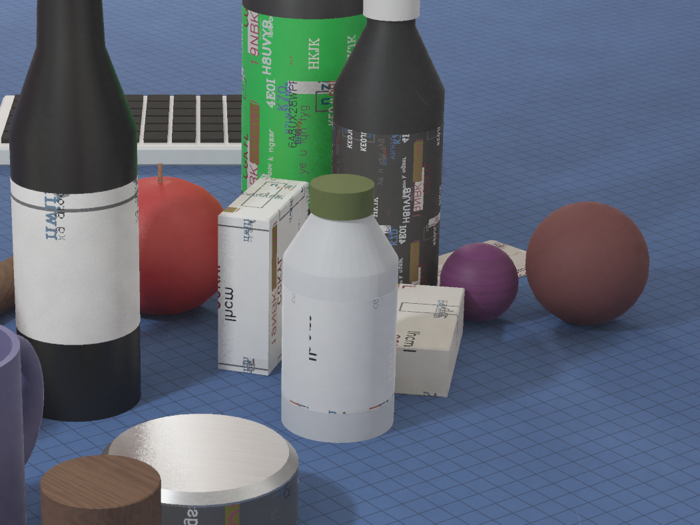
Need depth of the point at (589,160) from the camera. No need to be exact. About 55 inches
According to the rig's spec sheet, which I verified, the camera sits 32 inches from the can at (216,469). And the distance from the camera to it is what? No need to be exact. 32 inches
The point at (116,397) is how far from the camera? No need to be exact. About 37 inches
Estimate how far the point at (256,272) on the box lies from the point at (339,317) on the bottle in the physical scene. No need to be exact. About 3 inches
